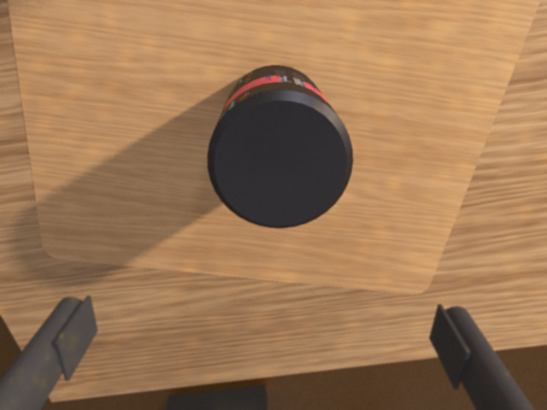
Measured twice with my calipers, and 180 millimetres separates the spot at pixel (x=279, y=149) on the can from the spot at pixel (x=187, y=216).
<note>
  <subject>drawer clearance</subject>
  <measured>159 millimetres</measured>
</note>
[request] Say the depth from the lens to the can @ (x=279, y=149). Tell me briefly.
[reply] 210 millimetres from the camera.
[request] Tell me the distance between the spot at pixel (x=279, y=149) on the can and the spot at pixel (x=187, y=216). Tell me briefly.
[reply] The stated value is 180 millimetres.
